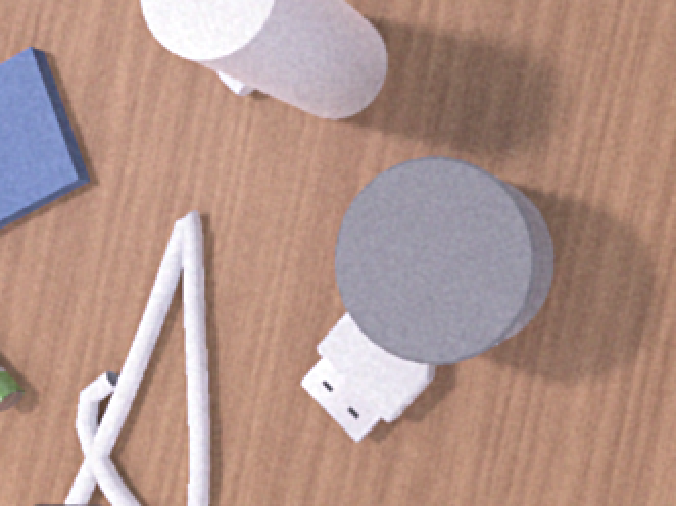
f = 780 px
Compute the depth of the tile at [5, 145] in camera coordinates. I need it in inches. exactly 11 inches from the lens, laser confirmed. 11 inches.
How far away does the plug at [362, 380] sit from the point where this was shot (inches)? 8.9 inches.
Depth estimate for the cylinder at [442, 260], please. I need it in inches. 7.4 inches.
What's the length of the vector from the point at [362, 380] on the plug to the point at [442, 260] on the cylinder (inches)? 2.2 inches.
